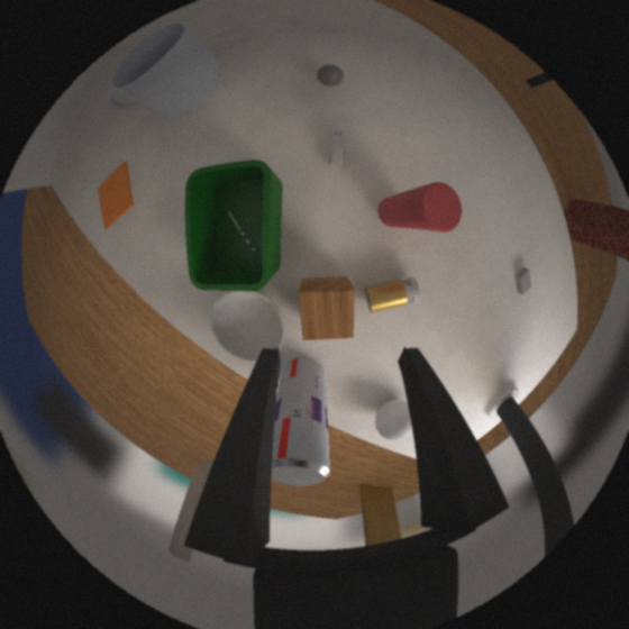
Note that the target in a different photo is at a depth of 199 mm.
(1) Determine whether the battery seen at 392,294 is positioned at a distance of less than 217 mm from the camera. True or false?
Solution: True.
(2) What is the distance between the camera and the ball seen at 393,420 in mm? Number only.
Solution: 227
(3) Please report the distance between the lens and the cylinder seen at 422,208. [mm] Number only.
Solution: 93
